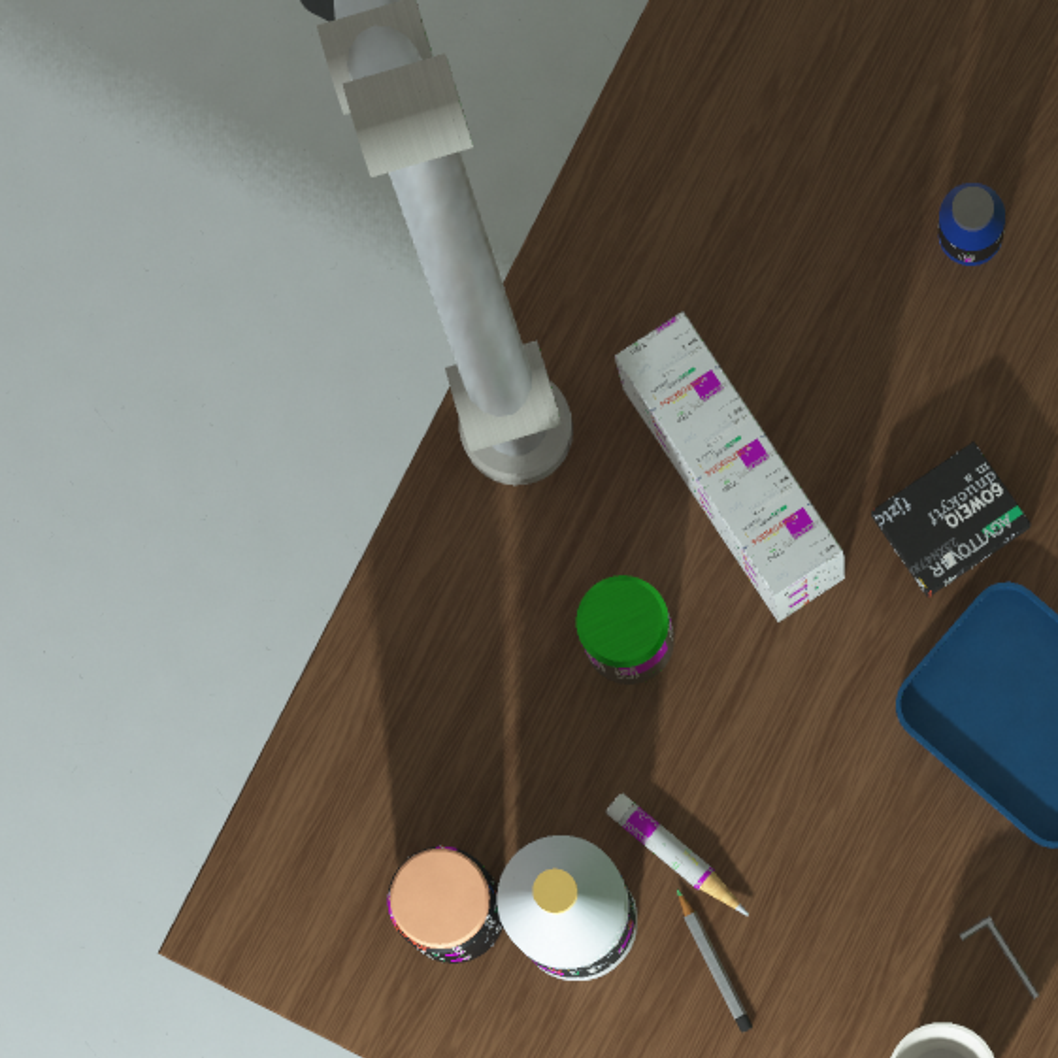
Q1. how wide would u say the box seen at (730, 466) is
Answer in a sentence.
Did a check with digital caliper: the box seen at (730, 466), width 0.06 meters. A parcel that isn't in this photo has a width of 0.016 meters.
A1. For the box seen at (730, 466), the width is 0.06 meters.

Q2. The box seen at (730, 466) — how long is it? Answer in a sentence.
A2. Along its longest axis, the box seen at (730, 466) measures 0.21 meters.

